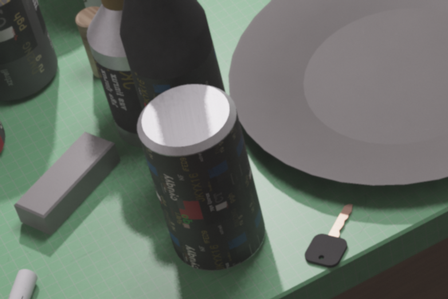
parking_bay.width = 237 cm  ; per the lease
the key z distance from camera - 105 cm
